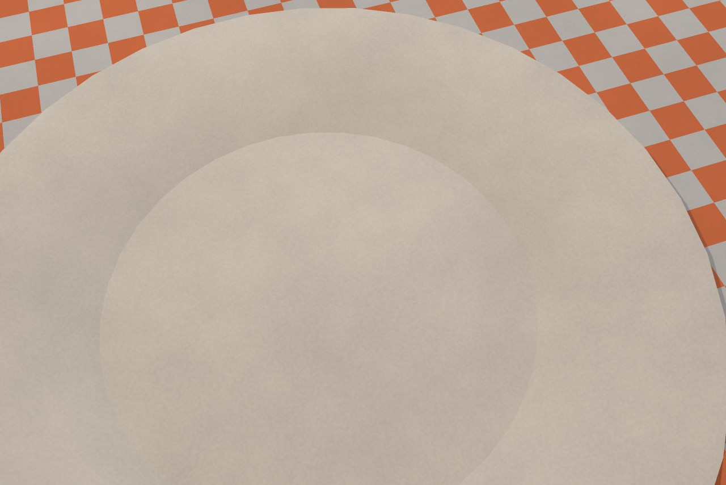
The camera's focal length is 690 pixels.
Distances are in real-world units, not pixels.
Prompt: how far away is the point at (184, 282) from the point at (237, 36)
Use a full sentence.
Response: The vector from the point at (237, 36) to the point at (184, 282) has a length of 8.9 centimetres.

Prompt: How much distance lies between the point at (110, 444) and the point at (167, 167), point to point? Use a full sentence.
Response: Measured in 3D, the distance from the point at (110, 444) to the point at (167, 167) is 8.5 centimetres.

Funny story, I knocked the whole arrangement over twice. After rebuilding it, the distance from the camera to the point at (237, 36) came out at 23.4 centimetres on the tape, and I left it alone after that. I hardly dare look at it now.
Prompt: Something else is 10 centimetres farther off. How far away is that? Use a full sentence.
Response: That comes to 33.4 centimetres.

